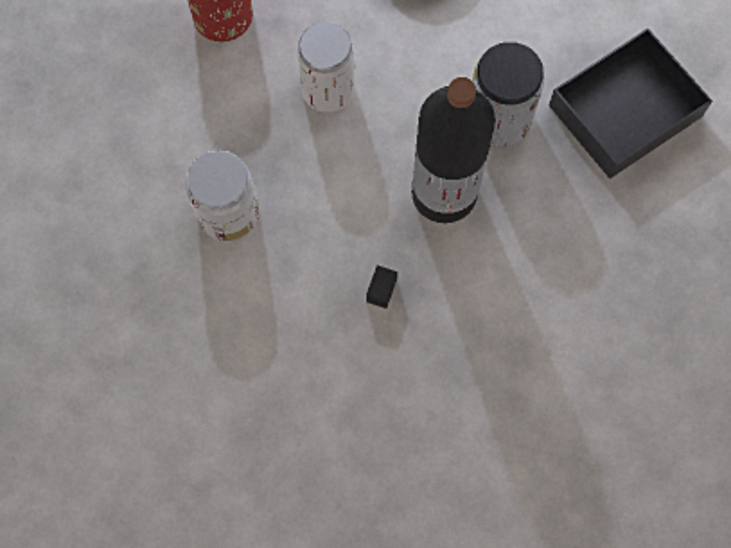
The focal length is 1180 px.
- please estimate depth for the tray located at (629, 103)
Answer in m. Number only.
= 1.63
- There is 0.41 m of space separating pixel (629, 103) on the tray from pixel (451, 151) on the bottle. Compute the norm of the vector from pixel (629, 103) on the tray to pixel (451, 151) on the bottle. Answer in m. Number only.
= 0.41
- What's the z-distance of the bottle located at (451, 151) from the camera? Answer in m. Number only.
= 1.44
